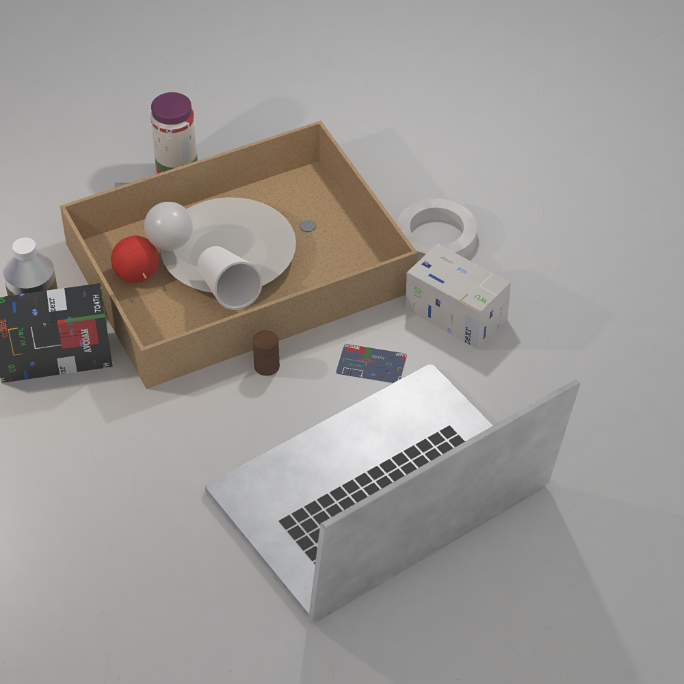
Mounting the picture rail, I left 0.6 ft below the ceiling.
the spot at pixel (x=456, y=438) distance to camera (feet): 7.7
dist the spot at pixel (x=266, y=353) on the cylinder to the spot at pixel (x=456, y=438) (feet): 0.9
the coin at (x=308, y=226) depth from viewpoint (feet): 8.5
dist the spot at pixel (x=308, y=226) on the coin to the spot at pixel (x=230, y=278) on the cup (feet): 0.5
